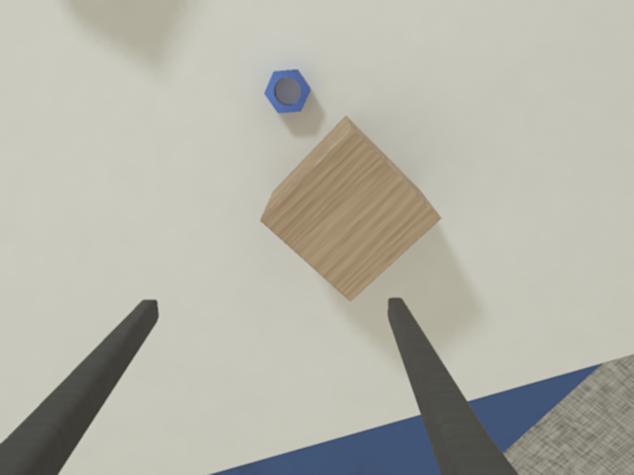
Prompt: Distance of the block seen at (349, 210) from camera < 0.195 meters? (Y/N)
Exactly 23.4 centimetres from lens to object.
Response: N

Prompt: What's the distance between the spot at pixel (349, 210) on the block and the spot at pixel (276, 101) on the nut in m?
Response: 0.077 meters

